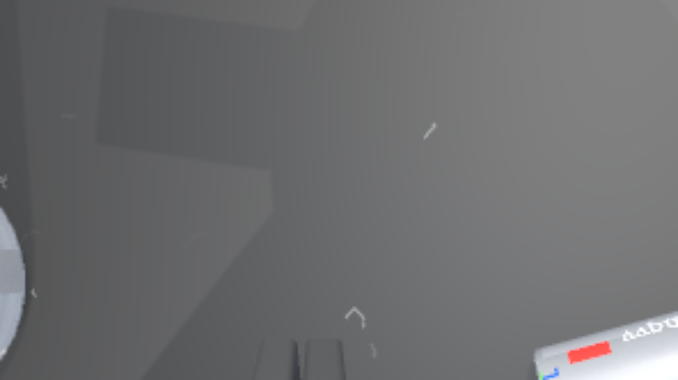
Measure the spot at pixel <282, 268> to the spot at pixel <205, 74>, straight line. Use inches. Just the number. 1.7
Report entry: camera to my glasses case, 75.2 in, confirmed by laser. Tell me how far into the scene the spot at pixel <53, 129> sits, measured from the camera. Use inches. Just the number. 8
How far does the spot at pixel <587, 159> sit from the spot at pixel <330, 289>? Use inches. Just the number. 2.3
